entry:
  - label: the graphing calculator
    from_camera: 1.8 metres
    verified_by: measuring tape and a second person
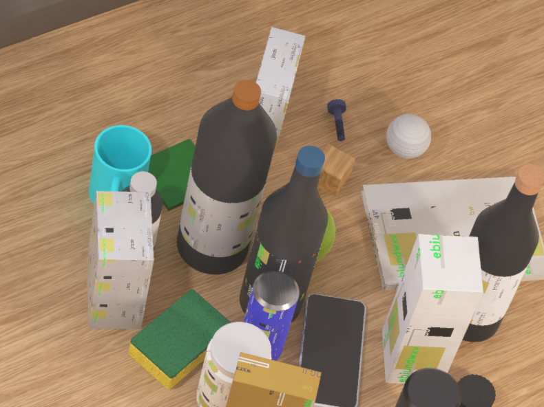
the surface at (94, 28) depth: 2.64 metres
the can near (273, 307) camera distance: 2.29 metres
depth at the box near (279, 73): 2.52 metres
